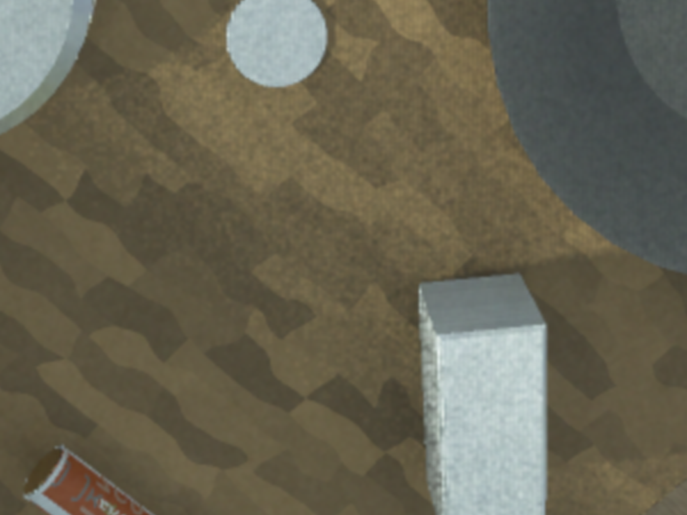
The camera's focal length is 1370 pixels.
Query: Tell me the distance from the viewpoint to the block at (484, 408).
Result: 364 millimetres
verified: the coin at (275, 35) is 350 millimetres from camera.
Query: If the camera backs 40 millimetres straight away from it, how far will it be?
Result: 390 millimetres
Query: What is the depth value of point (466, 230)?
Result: 378 millimetres
